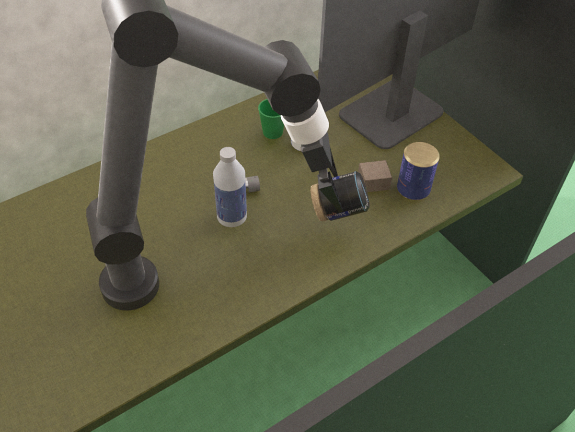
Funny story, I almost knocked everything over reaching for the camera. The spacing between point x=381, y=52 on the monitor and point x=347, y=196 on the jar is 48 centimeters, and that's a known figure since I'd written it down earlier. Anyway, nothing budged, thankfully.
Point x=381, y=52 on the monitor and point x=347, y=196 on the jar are 48 centimeters apart.
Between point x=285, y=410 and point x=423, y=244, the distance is 93.7 centimeters.
